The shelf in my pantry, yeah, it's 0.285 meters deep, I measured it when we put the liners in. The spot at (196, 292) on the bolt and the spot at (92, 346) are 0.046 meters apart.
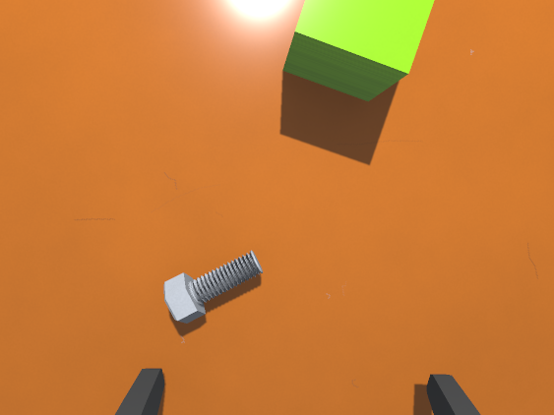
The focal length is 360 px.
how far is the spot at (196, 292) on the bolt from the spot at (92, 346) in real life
0.046 meters
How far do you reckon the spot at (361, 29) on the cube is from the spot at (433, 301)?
0.098 meters
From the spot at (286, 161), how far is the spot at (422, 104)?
0.053 meters
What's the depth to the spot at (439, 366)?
0.139 meters
